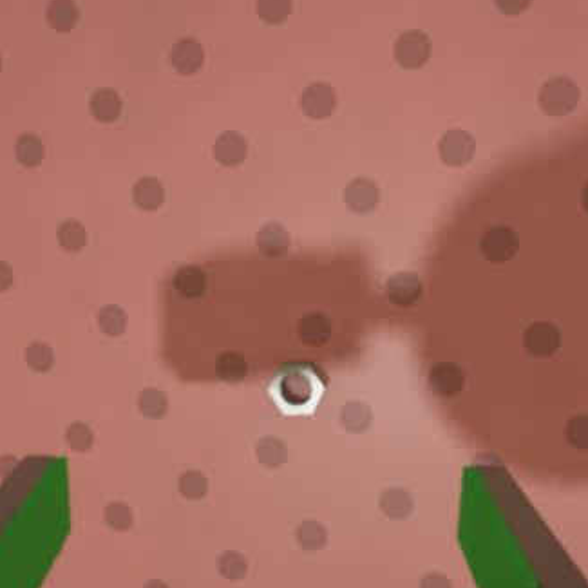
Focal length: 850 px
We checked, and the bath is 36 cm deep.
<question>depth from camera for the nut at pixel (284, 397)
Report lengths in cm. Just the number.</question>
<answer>22.1</answer>
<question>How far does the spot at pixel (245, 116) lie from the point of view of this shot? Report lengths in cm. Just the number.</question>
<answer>22.1</answer>
